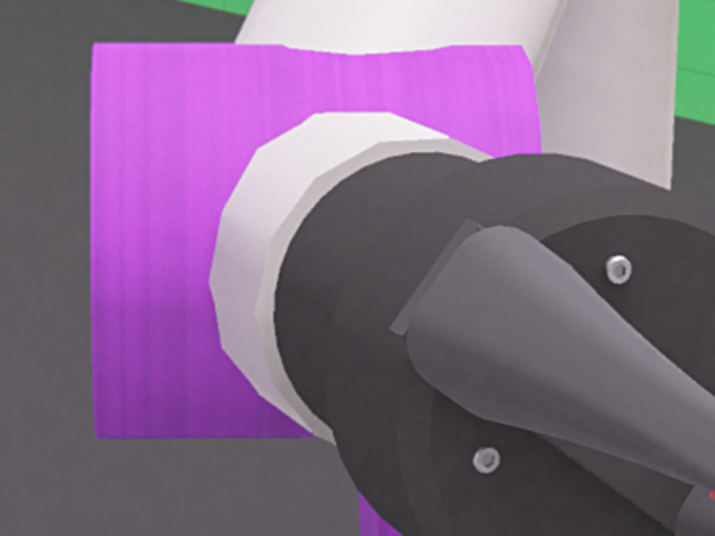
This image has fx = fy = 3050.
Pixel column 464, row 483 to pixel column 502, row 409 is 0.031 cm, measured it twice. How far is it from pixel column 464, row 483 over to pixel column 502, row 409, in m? It looks closer to 0.031 m, so I'd double-check that 0.031 cm.
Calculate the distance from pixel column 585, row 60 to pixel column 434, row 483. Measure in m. Straight line: 0.303 m.
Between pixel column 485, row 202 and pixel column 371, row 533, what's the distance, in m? ~0.33 m
